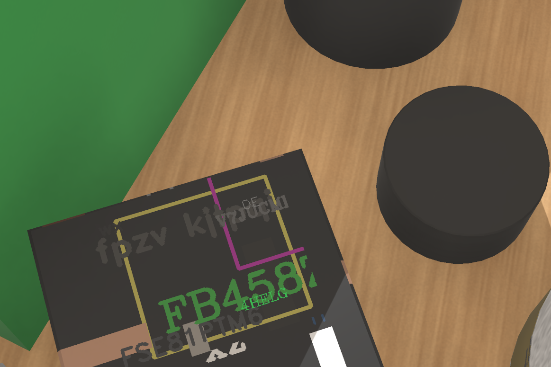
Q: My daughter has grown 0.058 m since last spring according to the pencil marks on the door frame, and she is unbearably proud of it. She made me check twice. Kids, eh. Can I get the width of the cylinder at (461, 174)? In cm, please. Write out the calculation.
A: Distance: about 28.2 cm
Endpoints: (385, 137), (533, 211)
Apparent size = sqrt((533 - 385)^2 + (211 - 137)^2) = 165 px
Focal length: about 990 px
Real size = distance * apparent size / focal length = 28.2 * 165 / 990 = 4.7 cm
